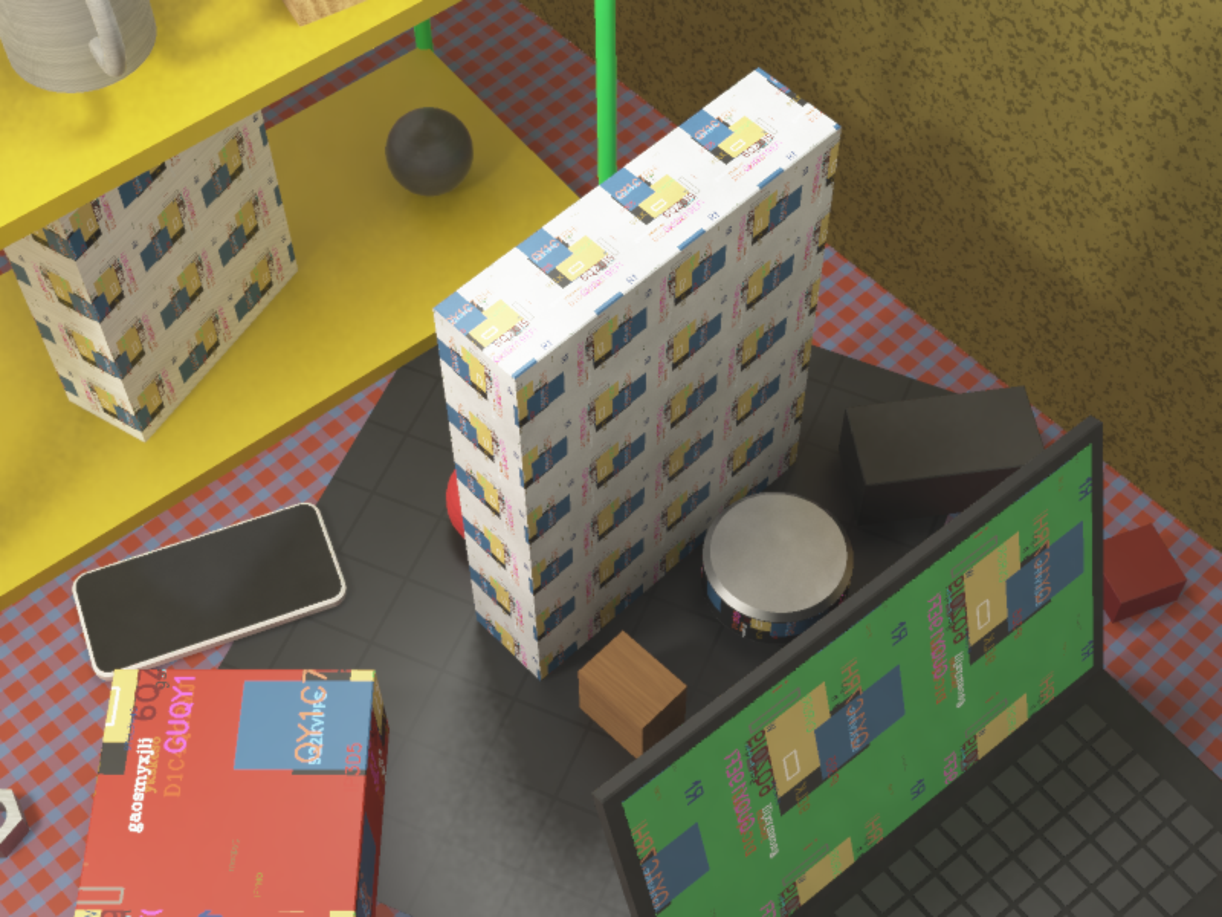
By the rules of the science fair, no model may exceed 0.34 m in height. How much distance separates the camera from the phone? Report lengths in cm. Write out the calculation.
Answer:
Physical size: about 14.7 cm
Endpoints: (84, 631), (334, 550)
Size in pixels = sqrt((334 - 84)^2 + (631 - 550)^2) = 263 px
Focal length: about 1910 px
Depth = focal length * physical size / size in pixels = 1910 * 14.7 / 263 = 106.8 cm
